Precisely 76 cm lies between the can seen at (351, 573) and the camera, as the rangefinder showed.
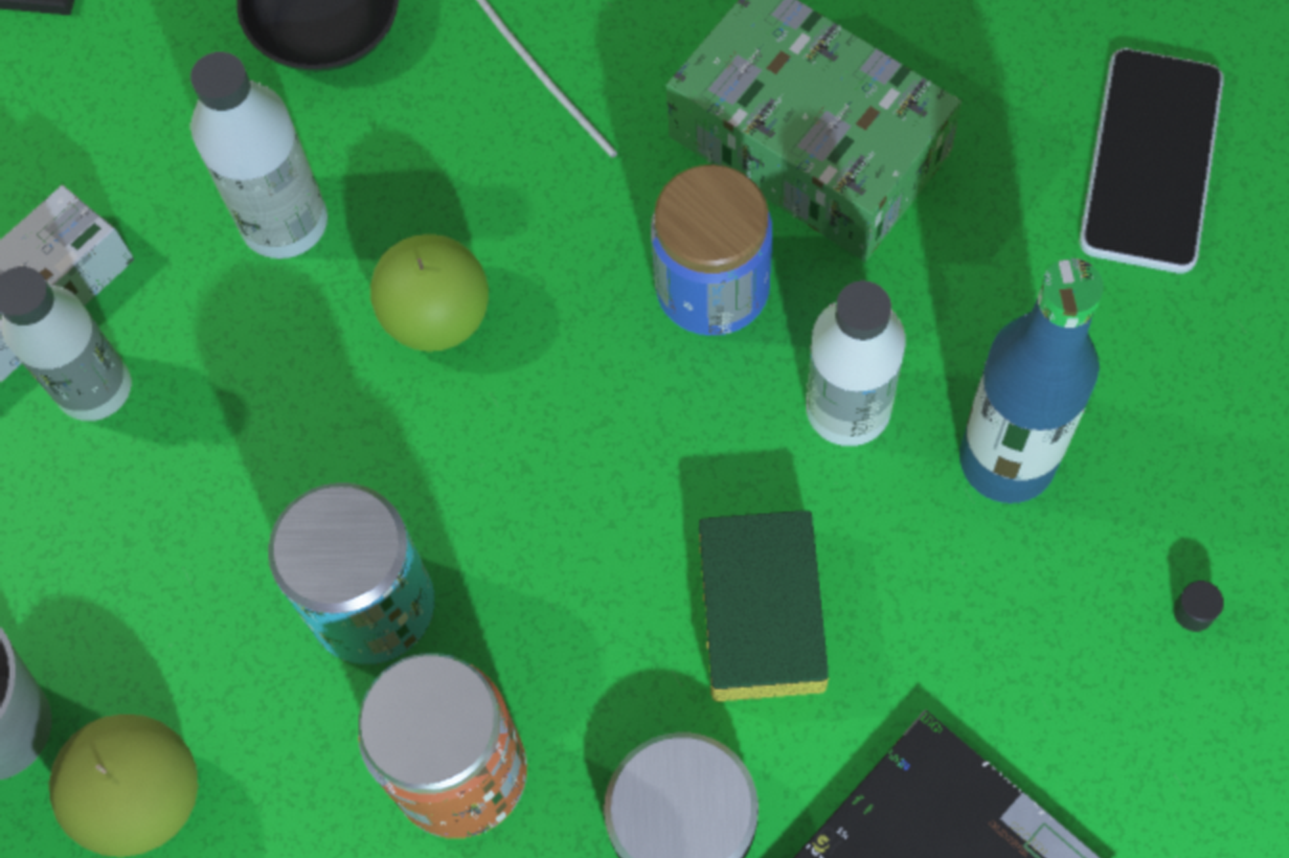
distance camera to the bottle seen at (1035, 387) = 75.6 cm
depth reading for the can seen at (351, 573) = 76 cm
